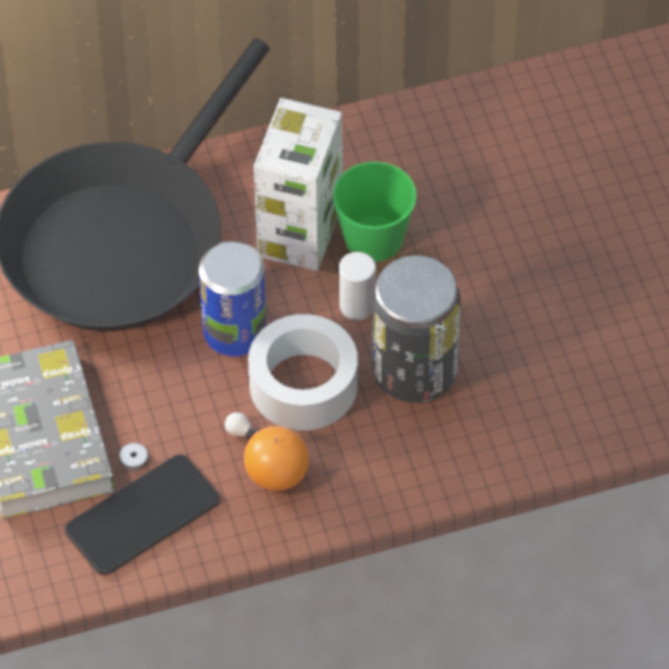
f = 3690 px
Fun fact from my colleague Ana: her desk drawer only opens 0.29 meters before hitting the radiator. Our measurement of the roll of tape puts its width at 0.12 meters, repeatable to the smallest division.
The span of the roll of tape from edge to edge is 0.12 meters.
